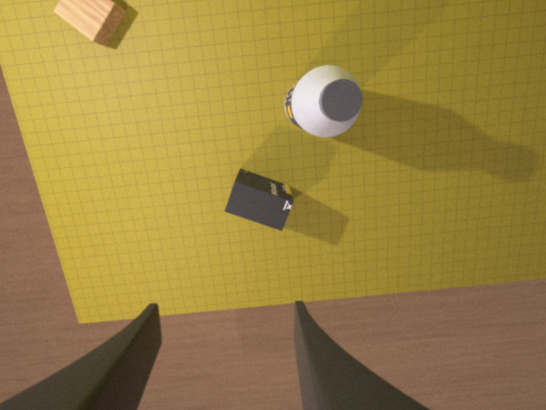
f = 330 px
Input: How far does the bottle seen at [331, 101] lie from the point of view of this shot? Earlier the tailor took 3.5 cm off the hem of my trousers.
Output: 23.9 cm.
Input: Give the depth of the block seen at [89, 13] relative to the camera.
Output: 36 cm.
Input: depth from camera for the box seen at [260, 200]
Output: 37 cm.
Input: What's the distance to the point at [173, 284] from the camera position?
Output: 49.1 cm.
